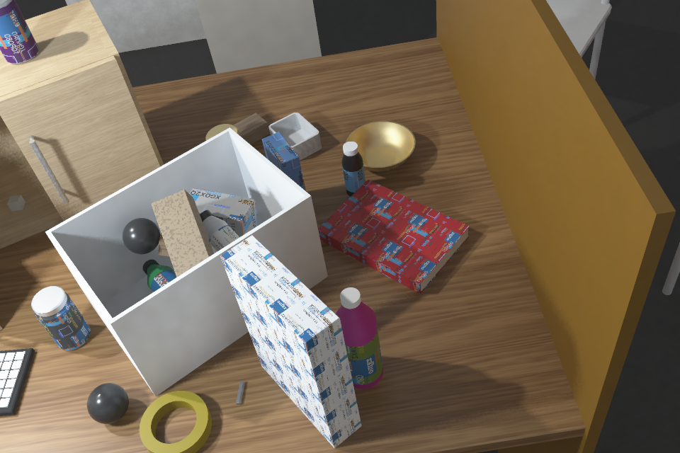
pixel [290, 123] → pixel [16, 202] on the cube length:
63 centimetres
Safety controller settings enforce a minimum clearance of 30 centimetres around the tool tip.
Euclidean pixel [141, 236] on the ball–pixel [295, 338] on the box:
46 centimetres
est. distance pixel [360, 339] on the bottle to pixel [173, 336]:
32 centimetres
